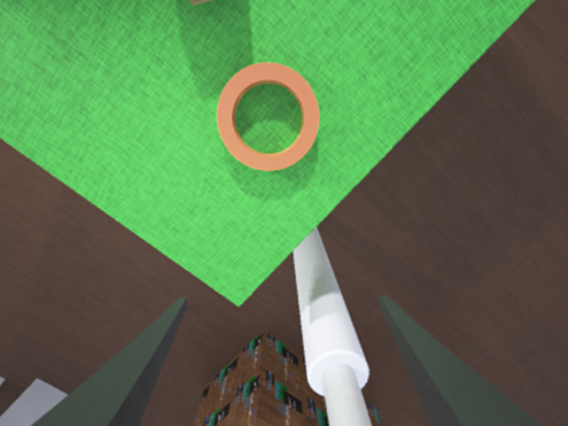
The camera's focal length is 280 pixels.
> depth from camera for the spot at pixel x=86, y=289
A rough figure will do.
Around 139cm.
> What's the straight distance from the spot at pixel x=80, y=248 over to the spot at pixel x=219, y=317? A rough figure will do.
Just about 75cm.
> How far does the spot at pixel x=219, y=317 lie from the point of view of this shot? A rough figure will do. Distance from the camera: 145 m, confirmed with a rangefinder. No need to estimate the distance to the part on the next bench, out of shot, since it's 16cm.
I think there's been a mix-up: it looks like 145cm, not 145 m.
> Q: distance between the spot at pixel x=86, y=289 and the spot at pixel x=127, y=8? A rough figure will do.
Straight line: 151cm.
